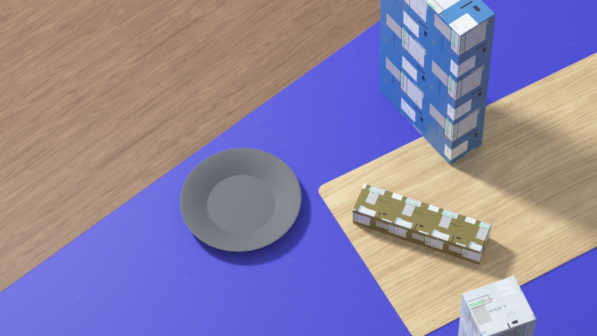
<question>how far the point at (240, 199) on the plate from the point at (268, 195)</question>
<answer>About 0.04 m, straight-line.</answer>
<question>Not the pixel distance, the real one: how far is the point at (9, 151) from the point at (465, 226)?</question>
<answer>Around 1.43 m.</answer>
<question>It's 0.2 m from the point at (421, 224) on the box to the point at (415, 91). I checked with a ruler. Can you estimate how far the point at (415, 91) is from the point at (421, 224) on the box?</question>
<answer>It's 0.2 m.</answer>
